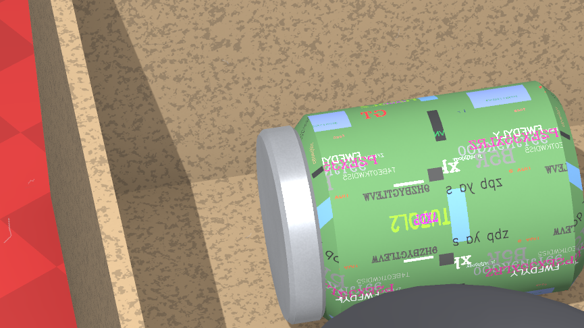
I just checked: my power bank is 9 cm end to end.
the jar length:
14 cm
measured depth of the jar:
140 cm
